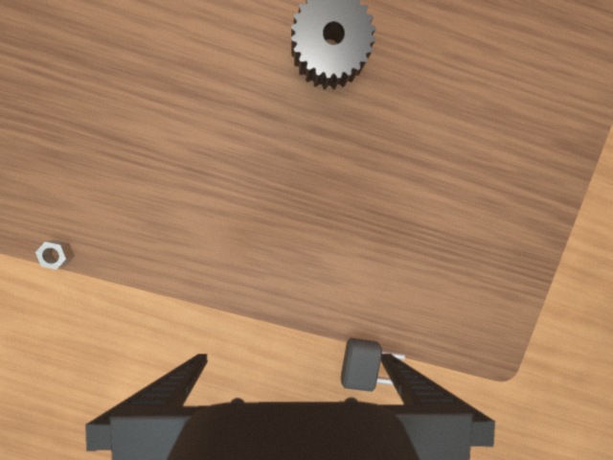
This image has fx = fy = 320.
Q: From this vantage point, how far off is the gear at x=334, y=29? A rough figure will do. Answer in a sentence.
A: Relative to the camera, the gear at x=334, y=29 sits at a depth of 0.19 m.
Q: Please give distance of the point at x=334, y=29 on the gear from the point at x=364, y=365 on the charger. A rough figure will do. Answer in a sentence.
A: Measured point to point, the point at x=334, y=29 on the gear and the point at x=364, y=365 on the charger are 0.21 m apart.
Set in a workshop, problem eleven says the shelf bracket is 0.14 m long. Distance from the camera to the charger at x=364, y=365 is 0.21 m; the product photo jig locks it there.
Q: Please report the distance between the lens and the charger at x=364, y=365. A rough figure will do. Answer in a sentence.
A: The camera is separated from the charger at x=364, y=365 by 0.21 m.
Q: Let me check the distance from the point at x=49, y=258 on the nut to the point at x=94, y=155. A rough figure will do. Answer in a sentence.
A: In the real scene, the point at x=49, y=258 on the nut and the point at x=94, y=155 are separated by 0.07 m, point to point.
